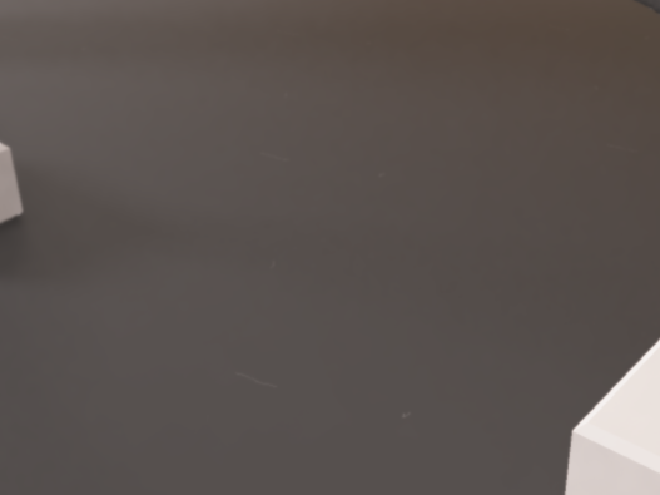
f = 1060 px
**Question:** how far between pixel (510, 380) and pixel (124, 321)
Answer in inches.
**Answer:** 5.8 inches

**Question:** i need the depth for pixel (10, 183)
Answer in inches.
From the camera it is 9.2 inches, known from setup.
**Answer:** 9.2 inches

